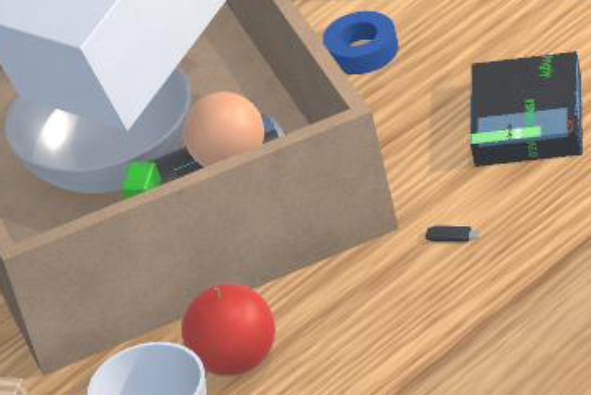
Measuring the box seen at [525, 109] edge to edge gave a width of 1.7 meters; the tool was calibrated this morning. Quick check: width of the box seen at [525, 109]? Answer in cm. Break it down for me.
1.7 meters can't be right, so I'll go by the picture.
Distance ≈ 242.6 cm
Edges: (470, 115), (580, 103)
Apparent size = √((580 - 470)² + (115 - 103)²) = 111 px
Focal length ≈ 3030 px
Real size = distance × apparent size / focal length = 242.6 × 111 / 3030 = 8.9 cm
